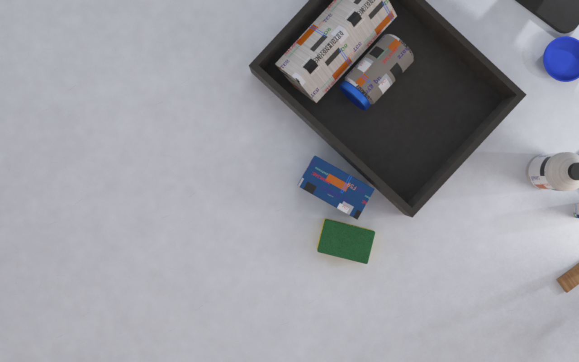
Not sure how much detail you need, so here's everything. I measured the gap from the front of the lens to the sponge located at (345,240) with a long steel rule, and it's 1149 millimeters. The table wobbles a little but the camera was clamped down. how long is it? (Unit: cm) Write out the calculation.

Depth ≈ 114.9 cm (from the question)
Edges: (320, 234), (371, 247)
Size in pixels = √((371 − 320)² + (247 − 234)²) = 53 px
Focal length ≈ 620 px
Actual size = depth × size in pixels / focal length = 114.9 × 53 / 620 = 9.8 cm
